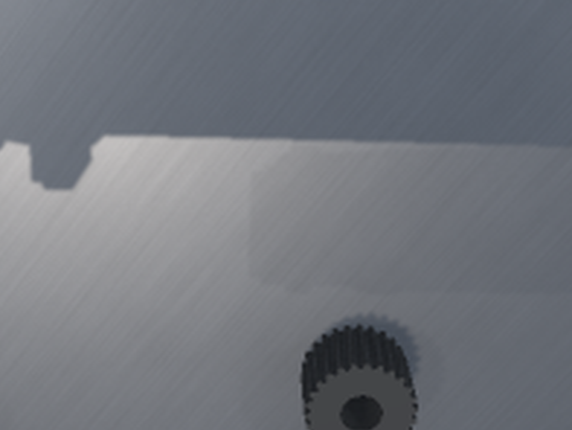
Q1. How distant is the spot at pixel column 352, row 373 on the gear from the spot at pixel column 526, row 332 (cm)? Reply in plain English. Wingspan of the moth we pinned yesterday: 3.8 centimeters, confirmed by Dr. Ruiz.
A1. Straight line: 4.1 centimeters.

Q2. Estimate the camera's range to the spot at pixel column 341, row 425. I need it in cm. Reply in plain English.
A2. Looks like 23.4 centimeters.

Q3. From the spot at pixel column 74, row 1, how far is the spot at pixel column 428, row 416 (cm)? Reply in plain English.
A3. Roughly 11.4 centimeters.

